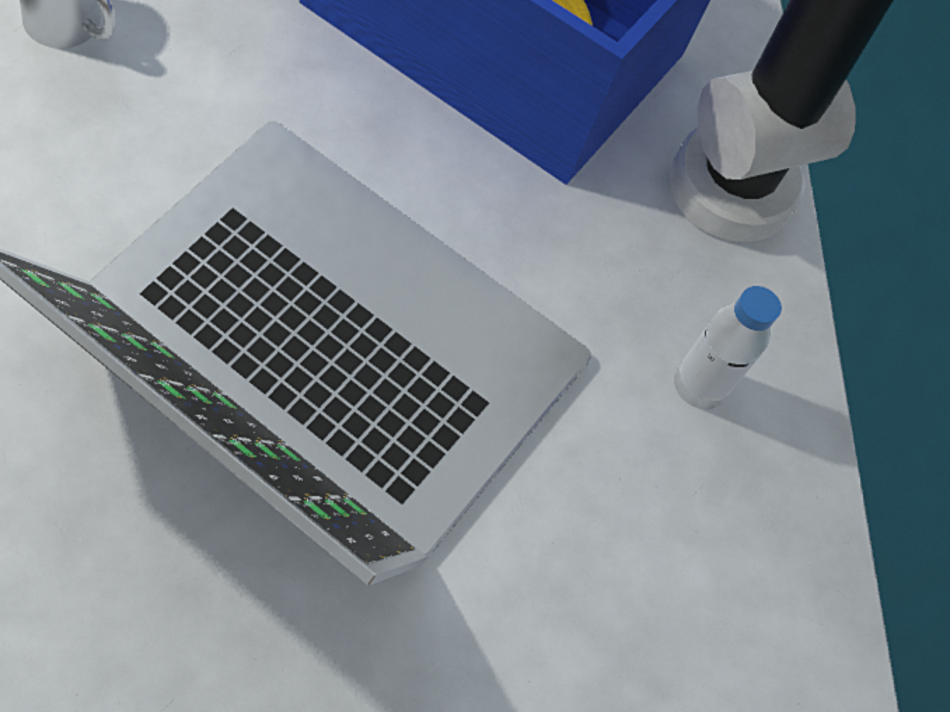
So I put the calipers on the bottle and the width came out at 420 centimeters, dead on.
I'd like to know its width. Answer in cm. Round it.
About 4 centimeters, going by the photo. Is 420 centimeters a typo?
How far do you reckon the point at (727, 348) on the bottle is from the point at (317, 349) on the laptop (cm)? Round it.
31 centimeters
